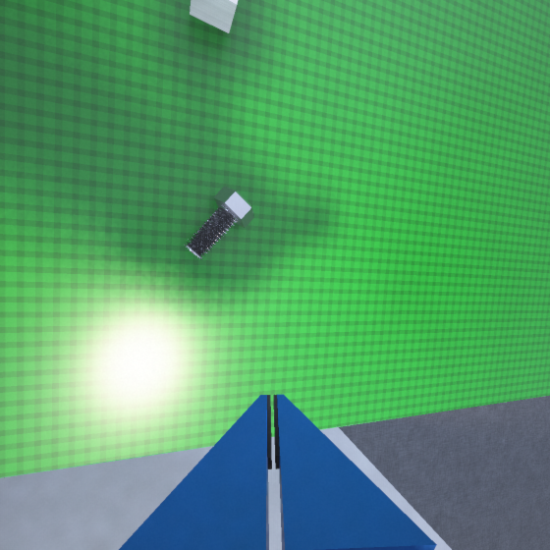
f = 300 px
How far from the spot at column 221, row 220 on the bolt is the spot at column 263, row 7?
~15.4 cm
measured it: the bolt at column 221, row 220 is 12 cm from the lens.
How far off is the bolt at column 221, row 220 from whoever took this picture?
12 cm
